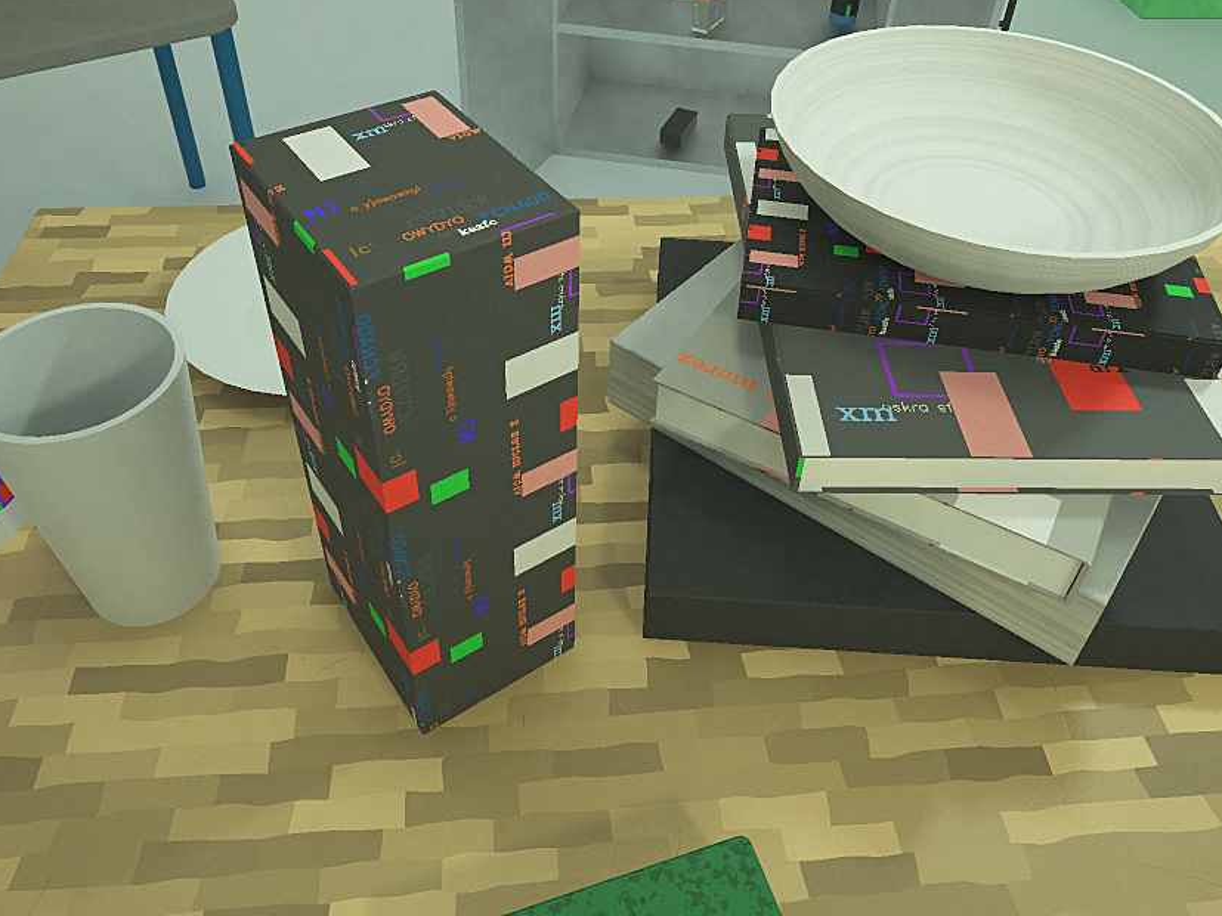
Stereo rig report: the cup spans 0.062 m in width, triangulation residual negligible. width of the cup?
0.062 m
